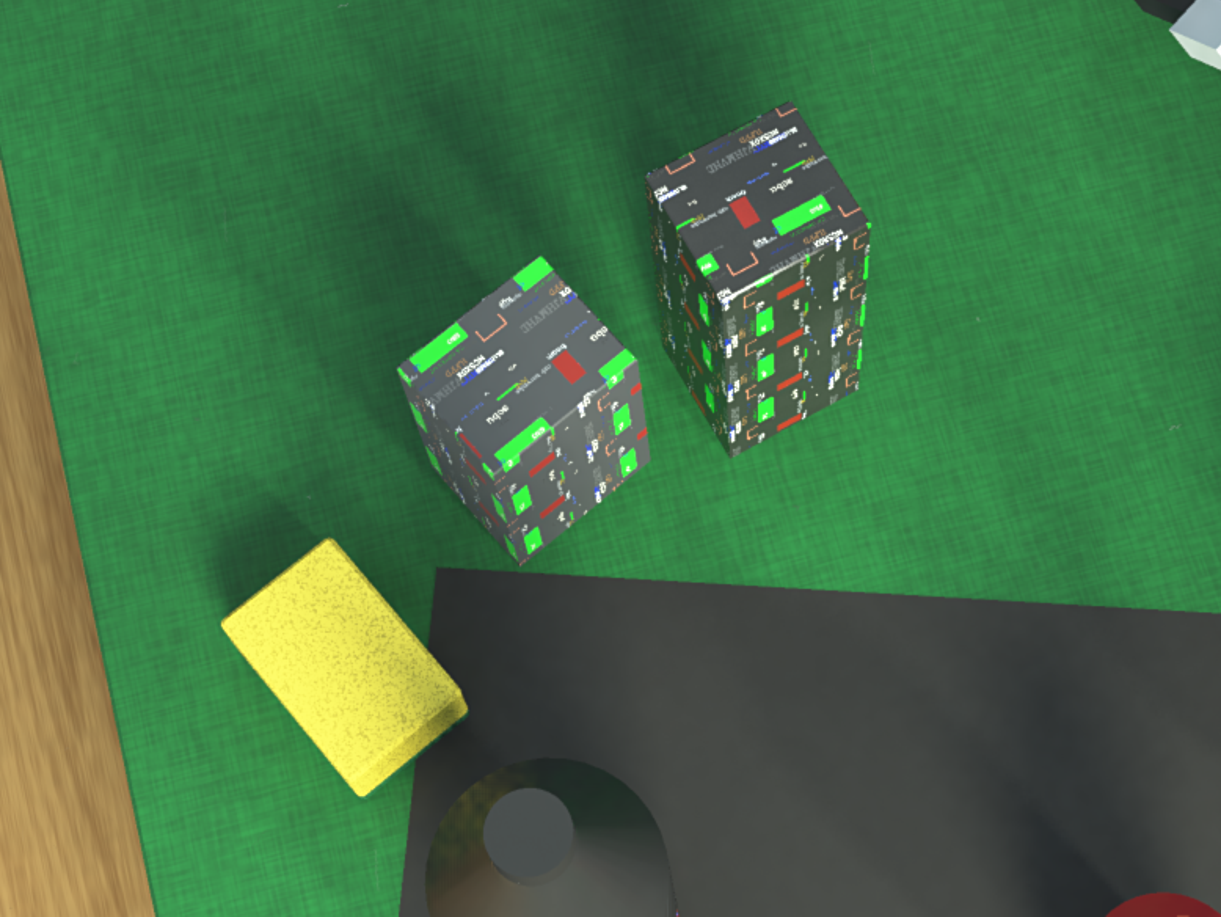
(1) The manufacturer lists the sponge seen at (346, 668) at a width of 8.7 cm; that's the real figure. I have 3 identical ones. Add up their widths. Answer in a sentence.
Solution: It works out to 26.1 cm.
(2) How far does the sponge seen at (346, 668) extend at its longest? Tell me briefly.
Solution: 14.2 cm.
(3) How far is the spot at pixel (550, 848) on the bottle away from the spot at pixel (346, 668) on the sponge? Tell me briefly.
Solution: 45.2 cm
